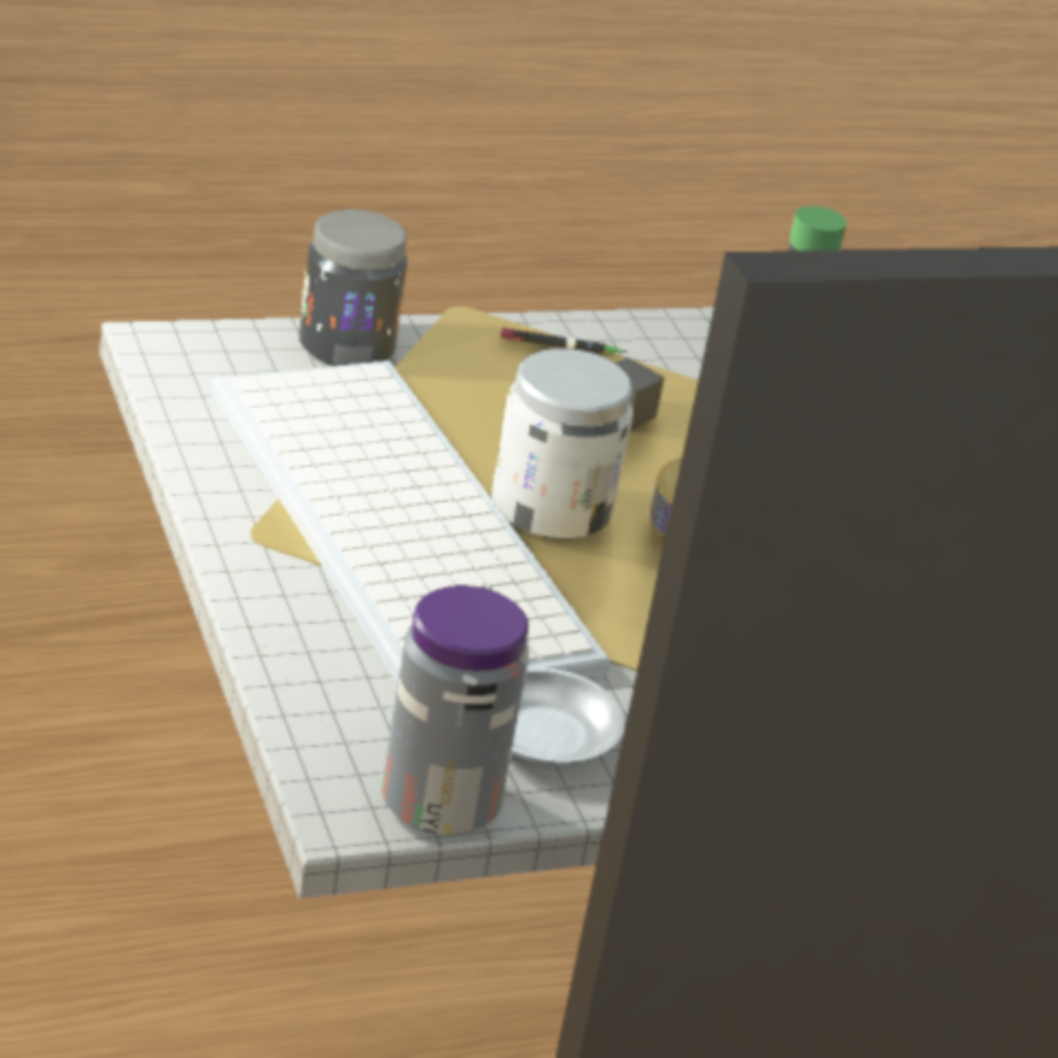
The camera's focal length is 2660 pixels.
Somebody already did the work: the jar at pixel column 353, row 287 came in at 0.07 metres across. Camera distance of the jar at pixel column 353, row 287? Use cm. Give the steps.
Real size ≈ 7.0 cm (as stated)
Opposite edges: (304, 282), (402, 294)
Apparent size = √((402 - 304)² + (294 - 282)²) = 99 px
Distance = focal length · real size / apparent size = 2660 · 7.0 / 99 = 188.1 cm
